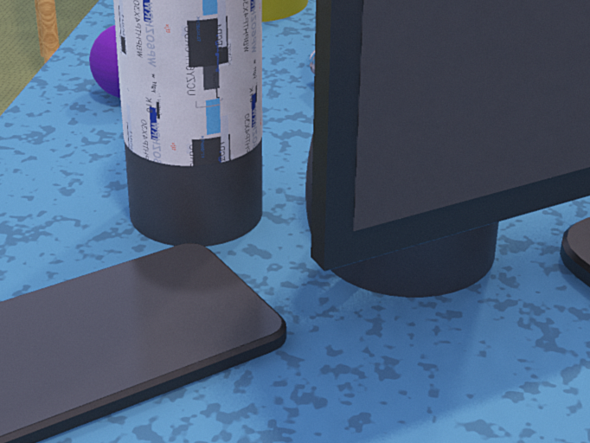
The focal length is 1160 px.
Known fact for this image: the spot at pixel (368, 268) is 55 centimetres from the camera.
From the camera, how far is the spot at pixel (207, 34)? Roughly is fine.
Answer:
That's 53 centimetres.
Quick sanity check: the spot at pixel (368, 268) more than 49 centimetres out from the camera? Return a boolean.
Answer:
True
